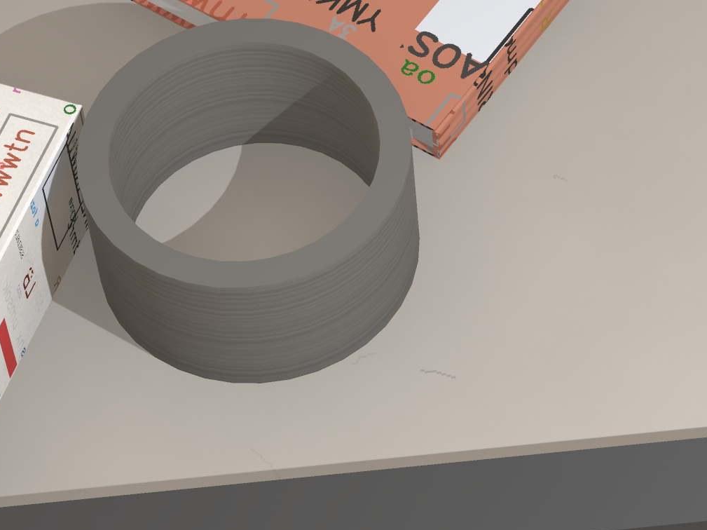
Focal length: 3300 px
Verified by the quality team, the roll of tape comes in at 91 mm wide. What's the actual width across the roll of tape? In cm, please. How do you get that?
True size = 9.1 cm (from the question)
So the width is 9.1 cm.
